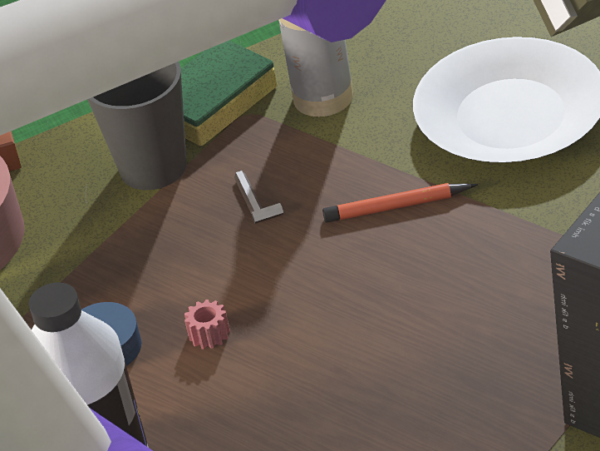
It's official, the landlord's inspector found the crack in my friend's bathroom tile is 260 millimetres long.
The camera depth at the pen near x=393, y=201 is 1610 millimetres.
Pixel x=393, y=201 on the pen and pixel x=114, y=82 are 536 millimetres apart.
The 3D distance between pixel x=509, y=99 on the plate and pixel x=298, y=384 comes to 315 millimetres.
